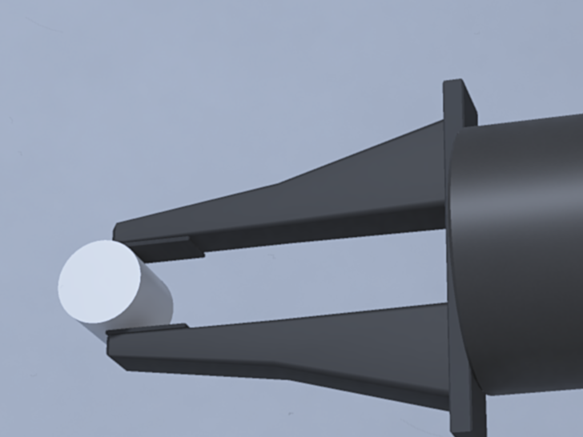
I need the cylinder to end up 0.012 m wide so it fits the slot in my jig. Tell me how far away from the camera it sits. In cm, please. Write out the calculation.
Real size ≈ 2.9 cm
Opposite edges: (71, 255), (146, 326)
Size in the image = √((146 - 71)² + (326 - 255)²) = 103 px
Focal length ≈ 1750 px
Distance from the camera = focal length × real size / size in the image = 1750 × 2.9 / 103 = 49.3 cm
